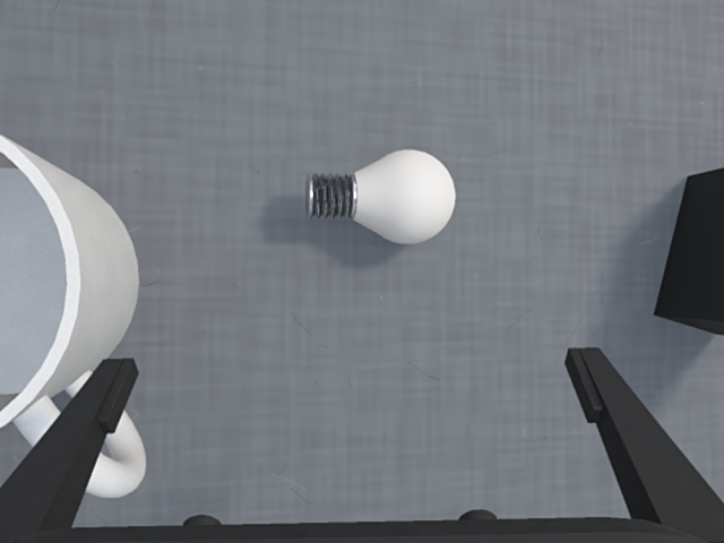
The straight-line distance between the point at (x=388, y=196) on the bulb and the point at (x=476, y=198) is 5.5 centimeters.
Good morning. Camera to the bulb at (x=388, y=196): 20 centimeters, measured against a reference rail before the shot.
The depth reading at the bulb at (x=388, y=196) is 20 centimeters.
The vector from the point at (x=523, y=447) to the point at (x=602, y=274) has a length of 8 centimeters.
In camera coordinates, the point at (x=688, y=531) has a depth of 8.5 centimeters.
